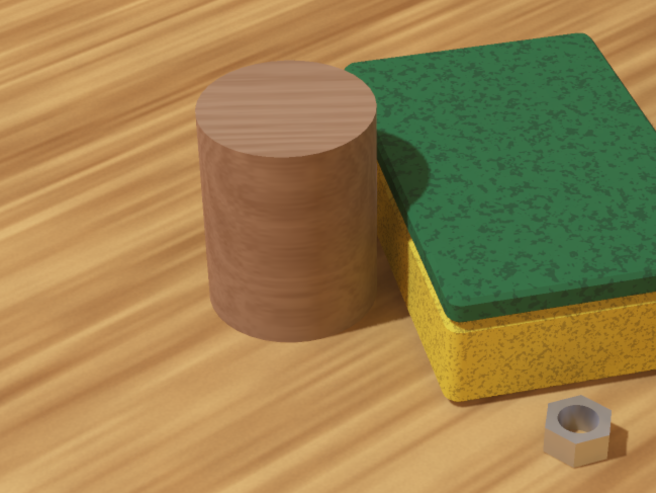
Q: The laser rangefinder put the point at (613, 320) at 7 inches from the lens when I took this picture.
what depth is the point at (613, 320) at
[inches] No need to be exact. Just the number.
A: 7
